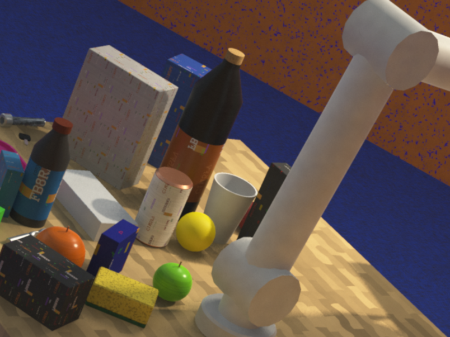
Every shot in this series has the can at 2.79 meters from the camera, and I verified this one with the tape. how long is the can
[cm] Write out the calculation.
Distance from the camera = 279.0 cm (given)
Edge pixels: (145, 244), (177, 169)
Size in the image = sqrt((177 - 145)^2 + (244 - 169)^2) = 82 px
Focal length ≈ 1520 px
True size = distance from the camera * size in the image / focal length = 279.0 * 82 / 1520 = 15.1 cm
